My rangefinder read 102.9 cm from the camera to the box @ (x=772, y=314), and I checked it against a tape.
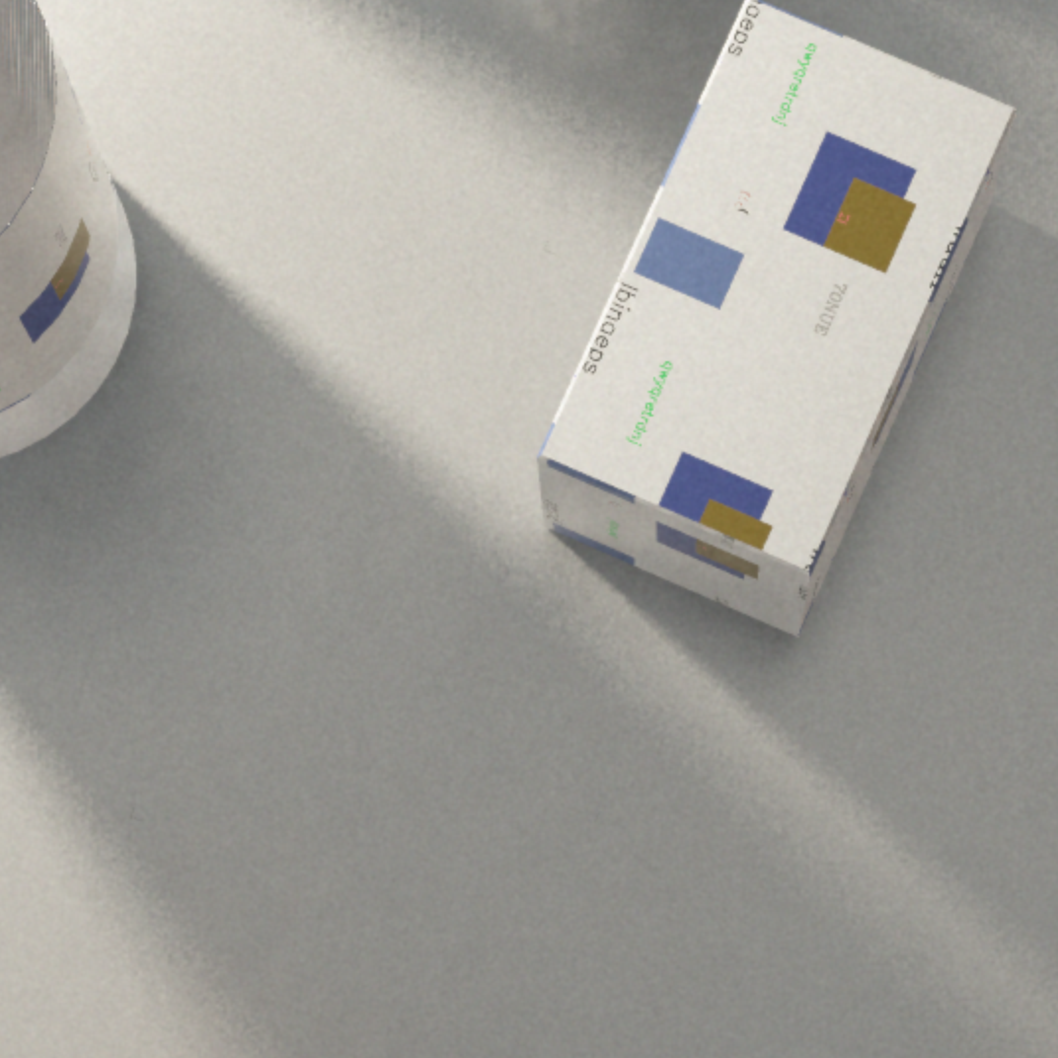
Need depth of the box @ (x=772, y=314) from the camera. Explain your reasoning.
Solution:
Depth = 102.9 cm (from the question)
No estimate is needed, so the answer is 102.9 cm.
